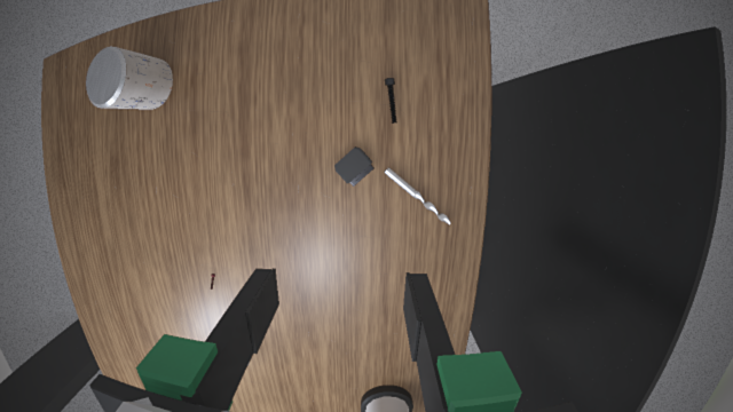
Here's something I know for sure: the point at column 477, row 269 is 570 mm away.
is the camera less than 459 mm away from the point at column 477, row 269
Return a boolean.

false

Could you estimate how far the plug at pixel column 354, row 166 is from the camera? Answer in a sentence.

That's 514 mm.

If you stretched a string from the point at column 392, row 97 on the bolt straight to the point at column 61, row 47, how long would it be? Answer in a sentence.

It comes to 2876 mm.

